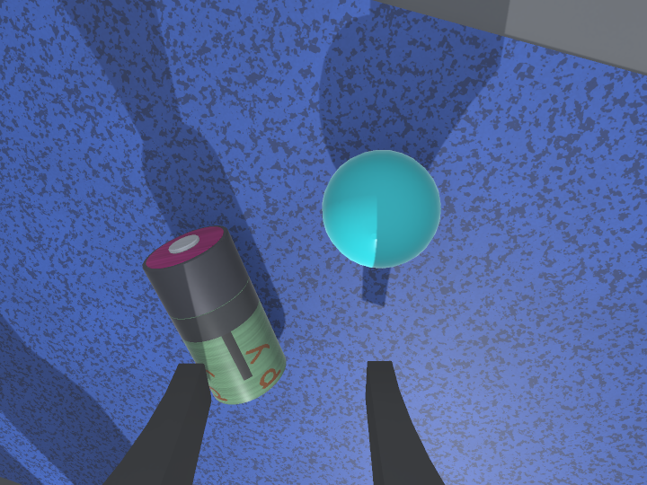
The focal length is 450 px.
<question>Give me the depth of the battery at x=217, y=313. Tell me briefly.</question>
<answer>Around 12.5 cm.</answer>
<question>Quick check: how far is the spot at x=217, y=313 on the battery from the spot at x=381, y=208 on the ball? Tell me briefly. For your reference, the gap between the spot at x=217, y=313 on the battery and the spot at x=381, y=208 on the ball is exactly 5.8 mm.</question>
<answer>5.8 mm can't be right. It looks like about 5.8 cm.</answer>
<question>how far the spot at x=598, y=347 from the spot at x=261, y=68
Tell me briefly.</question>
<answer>About 12.5 cm apart.</answer>
